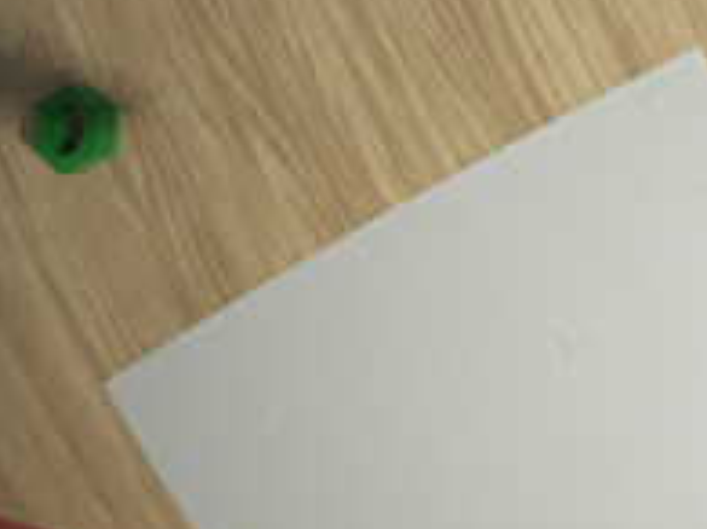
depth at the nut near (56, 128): 10.6 inches
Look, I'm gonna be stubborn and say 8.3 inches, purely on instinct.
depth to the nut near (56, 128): 10.6 inches
